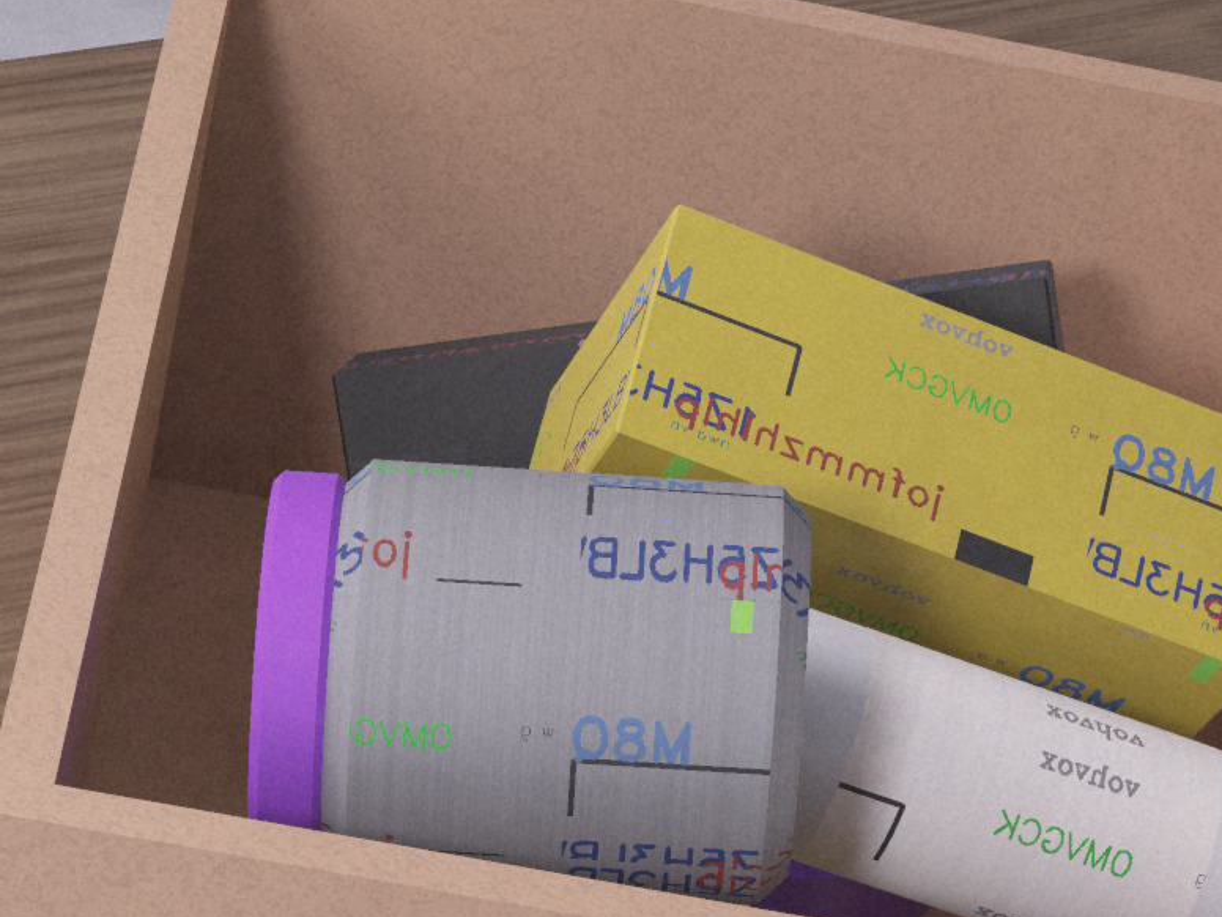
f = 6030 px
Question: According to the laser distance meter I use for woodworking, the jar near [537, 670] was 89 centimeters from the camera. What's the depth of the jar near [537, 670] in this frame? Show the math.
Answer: Depth ≈ 89.0 cm (as stated)
So the depth is 89.0 cm.
